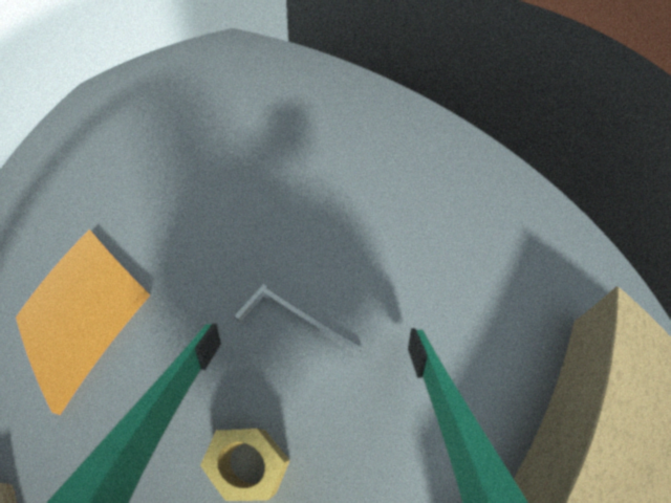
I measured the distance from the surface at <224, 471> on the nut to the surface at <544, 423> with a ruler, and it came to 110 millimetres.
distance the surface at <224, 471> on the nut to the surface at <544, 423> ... 110 millimetres
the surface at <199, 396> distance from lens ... 81 millimetres
